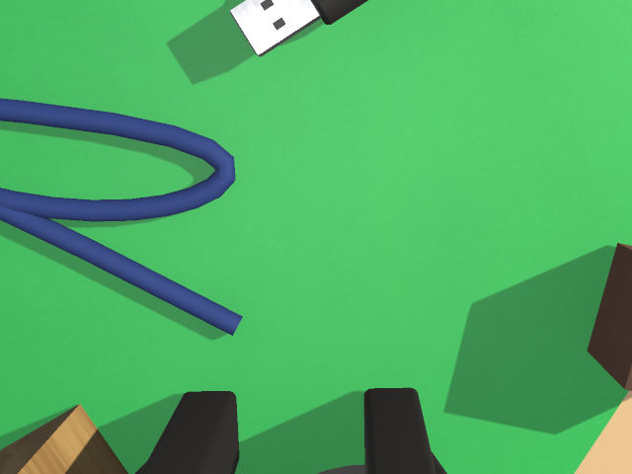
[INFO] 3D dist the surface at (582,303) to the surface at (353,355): 0.042 m
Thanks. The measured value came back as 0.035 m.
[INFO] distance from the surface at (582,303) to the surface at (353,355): 0.035 m
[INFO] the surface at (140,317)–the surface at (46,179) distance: 0.024 m
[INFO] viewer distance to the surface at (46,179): 0.107 m
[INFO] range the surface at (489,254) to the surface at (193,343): 0.046 m
